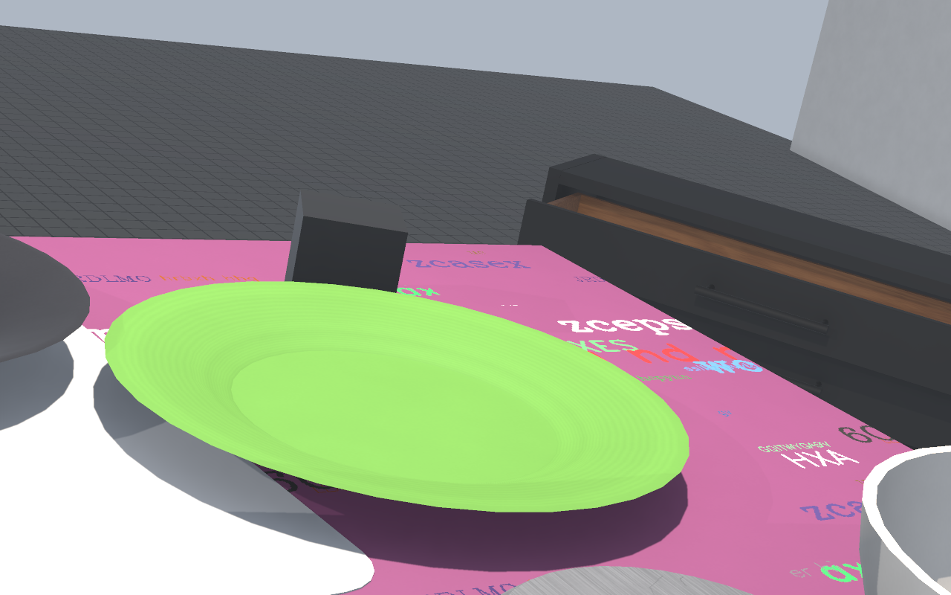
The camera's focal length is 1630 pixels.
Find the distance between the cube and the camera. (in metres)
approximately 0.549 m
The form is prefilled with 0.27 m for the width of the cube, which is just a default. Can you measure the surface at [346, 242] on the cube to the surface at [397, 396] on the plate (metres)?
approximately 0.079 m
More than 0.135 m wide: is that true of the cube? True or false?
false
